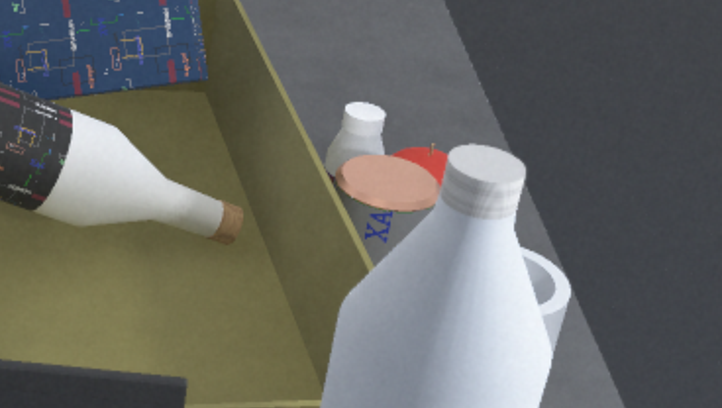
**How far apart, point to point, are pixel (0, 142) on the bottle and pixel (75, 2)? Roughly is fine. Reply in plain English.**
Around 6 in.

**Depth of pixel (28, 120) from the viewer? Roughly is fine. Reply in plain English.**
Approximately 35 in.

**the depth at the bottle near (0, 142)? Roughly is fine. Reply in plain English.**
It's roughly 35 in from the lens.

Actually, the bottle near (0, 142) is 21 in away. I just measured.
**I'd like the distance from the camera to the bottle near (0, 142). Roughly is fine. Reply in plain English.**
It's 21 in.

